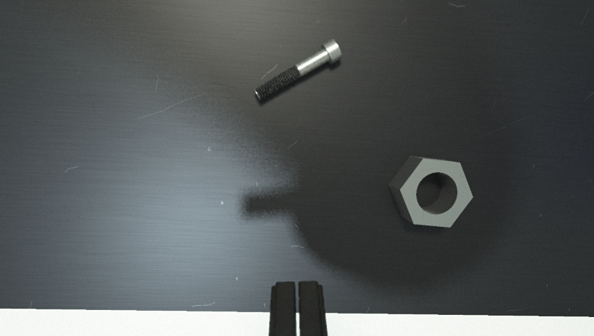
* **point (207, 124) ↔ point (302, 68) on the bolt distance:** 6.5 centimeters.
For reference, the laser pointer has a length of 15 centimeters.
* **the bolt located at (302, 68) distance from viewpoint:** 21.8 centimeters.
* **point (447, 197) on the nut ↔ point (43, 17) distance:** 25.5 centimeters.
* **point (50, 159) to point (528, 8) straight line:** 30 centimeters.
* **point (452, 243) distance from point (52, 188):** 24.7 centimeters.
